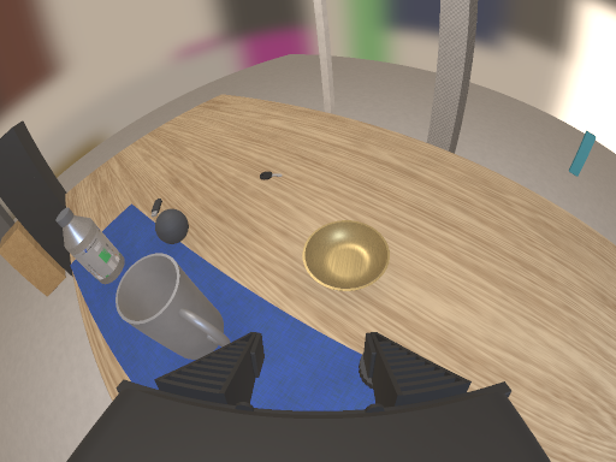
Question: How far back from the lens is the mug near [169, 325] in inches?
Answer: 7.8 inches

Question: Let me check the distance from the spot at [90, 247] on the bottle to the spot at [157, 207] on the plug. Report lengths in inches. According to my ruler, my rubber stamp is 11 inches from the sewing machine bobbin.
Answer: 6.8 inches

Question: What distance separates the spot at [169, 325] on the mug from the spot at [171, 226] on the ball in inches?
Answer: 7.7 inches

